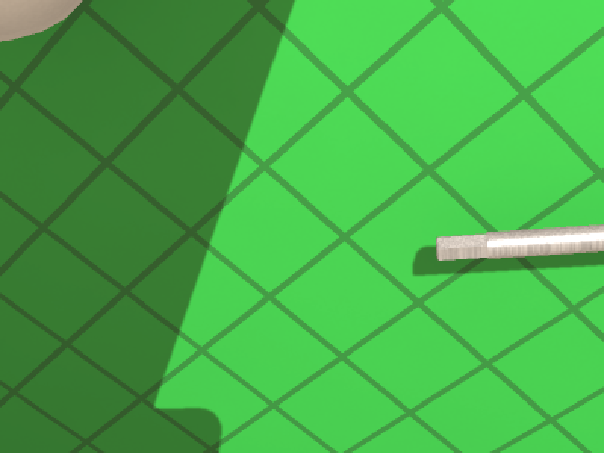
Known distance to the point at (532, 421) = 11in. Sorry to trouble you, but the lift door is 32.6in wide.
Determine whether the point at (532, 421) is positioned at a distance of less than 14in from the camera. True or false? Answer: True
